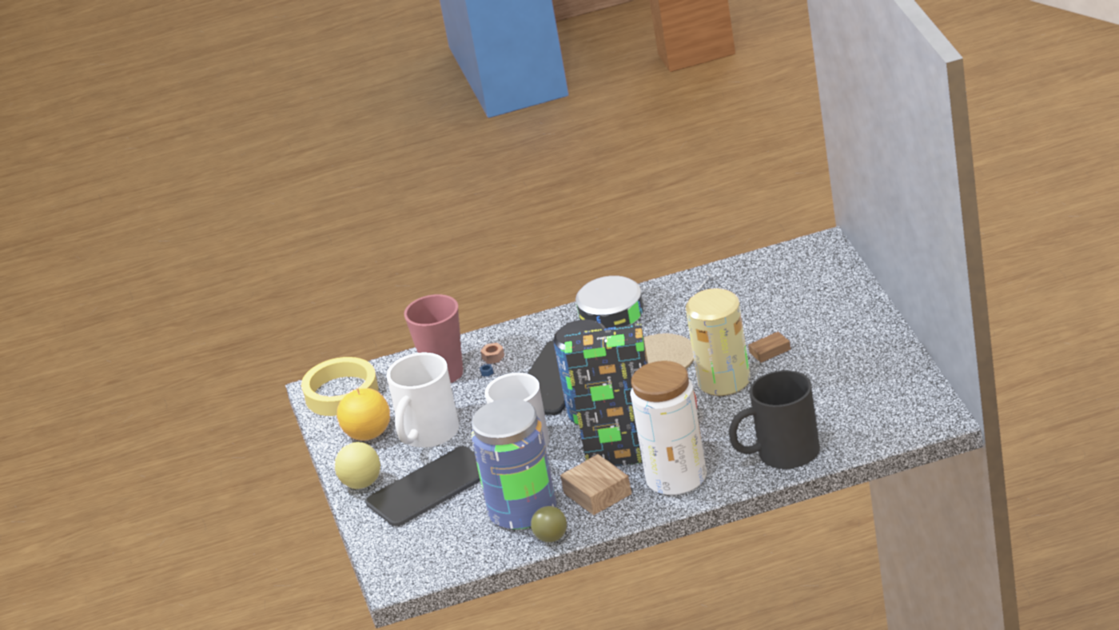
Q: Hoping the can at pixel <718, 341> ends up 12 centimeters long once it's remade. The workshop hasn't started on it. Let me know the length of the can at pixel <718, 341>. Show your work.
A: Distance ≈ 403.6 cm
Opposite edges: (709, 290), (726, 395)
Size in the image = √((726 - 709)² + (395 - 290)²) = 106 px
Focal length ≈ 3260 px
Real size = distance × size in the image / focal length = 403.6 × 106 / 3260 = 13.1 cm
